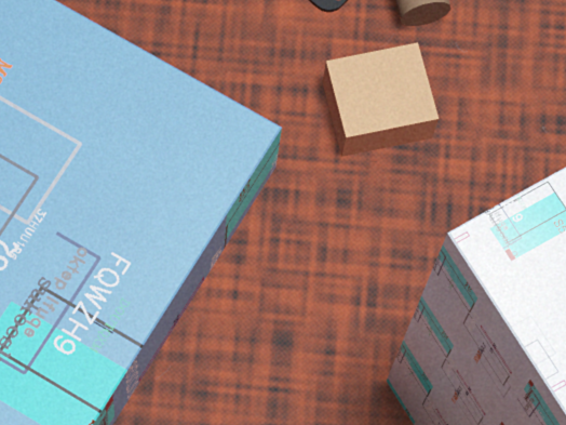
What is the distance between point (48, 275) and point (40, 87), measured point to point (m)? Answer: 0.089 m
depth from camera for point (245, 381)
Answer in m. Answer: 0.923 m
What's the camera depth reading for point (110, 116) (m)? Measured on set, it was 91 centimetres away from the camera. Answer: 0.91 m
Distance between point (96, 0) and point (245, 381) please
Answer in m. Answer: 0.204 m
